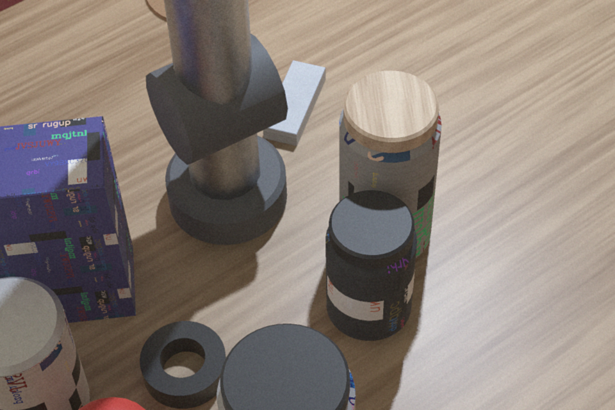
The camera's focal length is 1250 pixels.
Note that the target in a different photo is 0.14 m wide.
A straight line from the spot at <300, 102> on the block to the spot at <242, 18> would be 0.22 m long.
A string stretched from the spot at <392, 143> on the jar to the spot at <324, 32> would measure 0.29 m.
